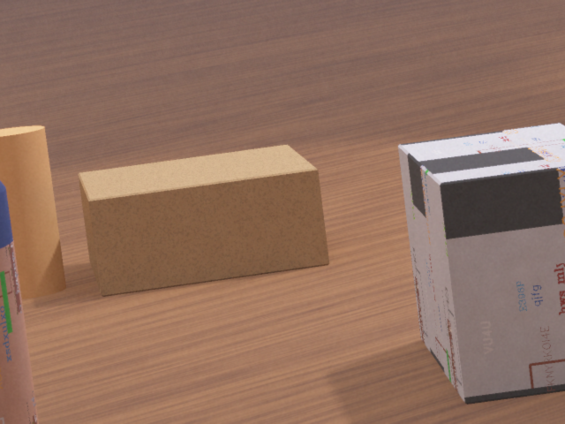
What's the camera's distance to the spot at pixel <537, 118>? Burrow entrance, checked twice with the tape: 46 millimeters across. 1754 millimeters.
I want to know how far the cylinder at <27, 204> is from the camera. 1273 millimeters.
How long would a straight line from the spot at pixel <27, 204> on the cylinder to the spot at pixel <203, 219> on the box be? 85 millimeters.
